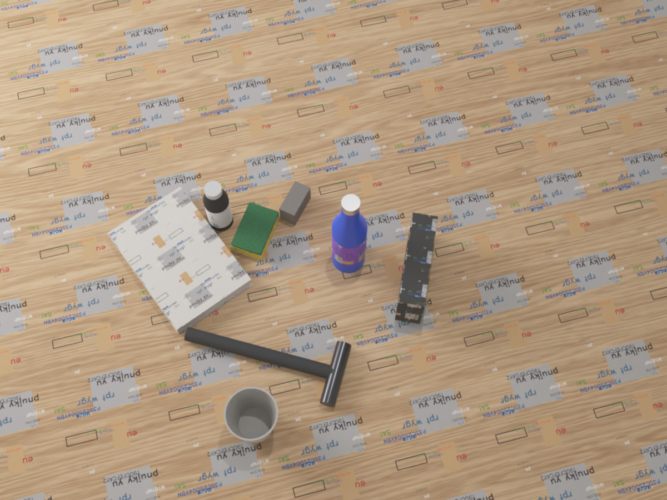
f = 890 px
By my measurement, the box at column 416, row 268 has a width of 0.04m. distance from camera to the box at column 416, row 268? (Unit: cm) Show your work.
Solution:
Real span ≈ 4.0 cm (given)
Edges: (403, 266), (429, 270)
Apparent span = sqrt((429 - 403)^2 + (270 - 266)^2) = 26 px
Depth = focal length * real span / apparent span = 890 * 4.0 / 26 = 136.9 cm
